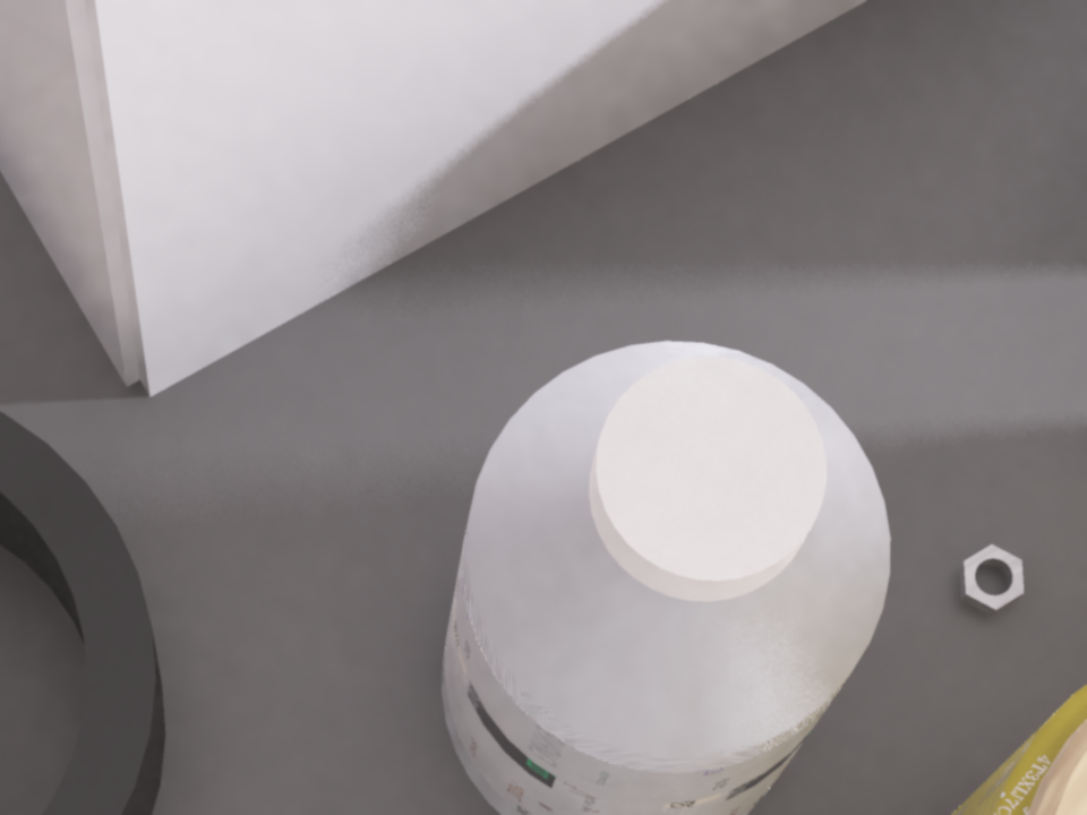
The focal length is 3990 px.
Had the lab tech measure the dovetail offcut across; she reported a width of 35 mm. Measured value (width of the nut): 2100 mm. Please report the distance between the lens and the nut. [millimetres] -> about 665 mm
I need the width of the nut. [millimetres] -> Roughly 12 mm. The 2100 mm figure must have the wrong number or unit.
